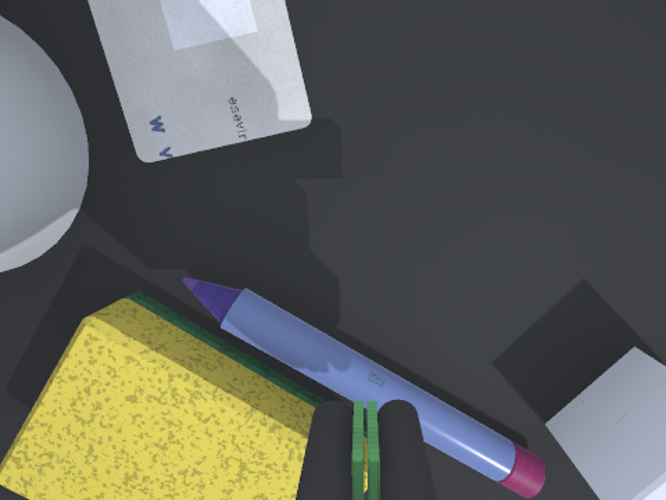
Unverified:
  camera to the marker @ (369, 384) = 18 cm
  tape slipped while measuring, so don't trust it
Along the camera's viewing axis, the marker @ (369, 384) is 12.2 cm out.
